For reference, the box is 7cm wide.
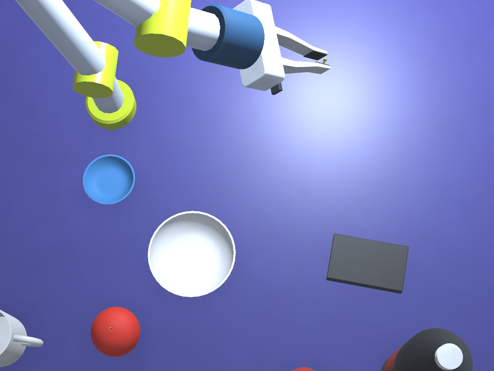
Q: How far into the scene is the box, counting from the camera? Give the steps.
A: Physical size = 7.0 cm (given)
Opposite edges: (363, 286), (372, 240)
Apparent size = sqrt((372 - 363)**2 + (286 - 240)**2) = 47 px
Focal length ~ 860 px
Distance = focal length * physical size / apparent size = 860 * 7.0 / 47 = 128.1 cm
